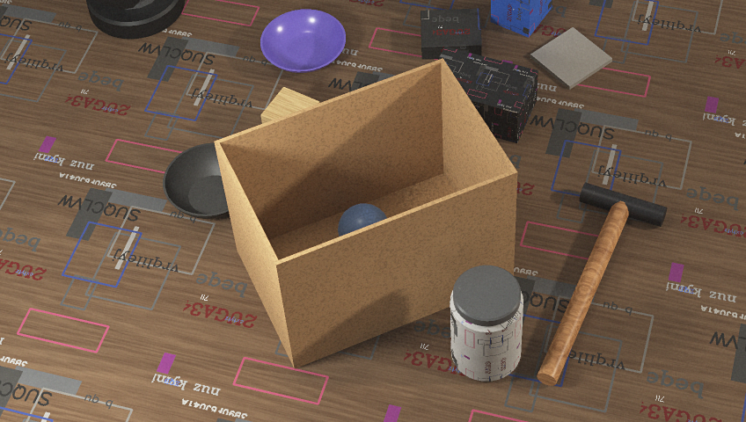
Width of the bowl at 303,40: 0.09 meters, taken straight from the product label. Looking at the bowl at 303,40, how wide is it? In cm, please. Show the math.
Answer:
Physical size: about 9.0 cm (your figure)
There's nothing to calculate: the width is 9.0 cm.
